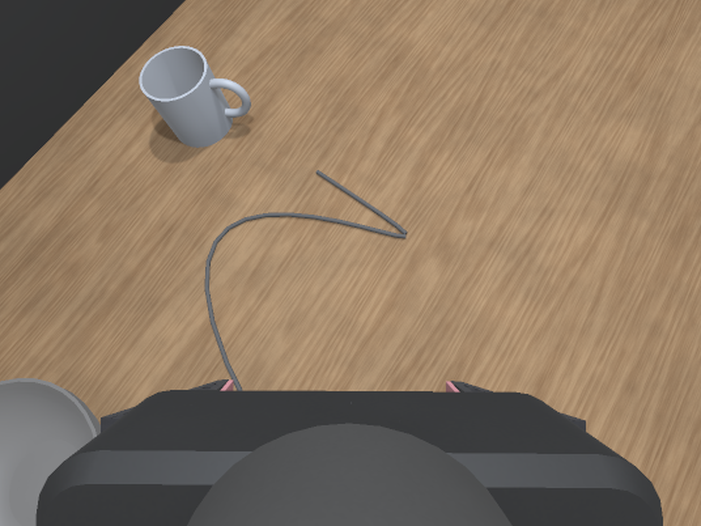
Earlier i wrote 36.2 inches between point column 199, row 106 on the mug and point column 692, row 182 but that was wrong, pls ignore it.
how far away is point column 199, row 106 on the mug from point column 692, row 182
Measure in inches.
roughly 20.2 inches
